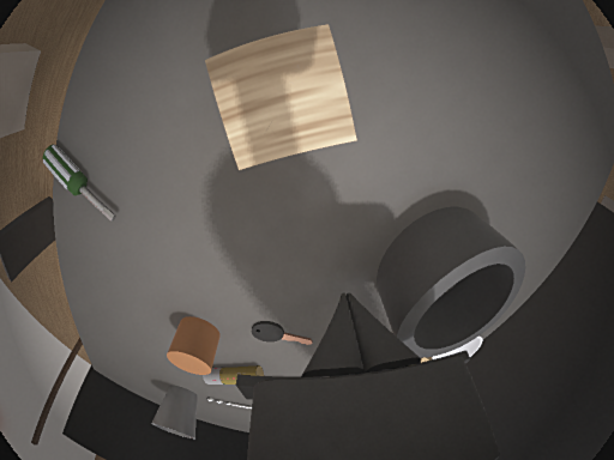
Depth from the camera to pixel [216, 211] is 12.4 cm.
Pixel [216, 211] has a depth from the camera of 12.4 cm.
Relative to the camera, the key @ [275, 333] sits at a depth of 17.6 cm.
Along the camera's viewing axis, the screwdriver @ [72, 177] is 9.1 cm out.
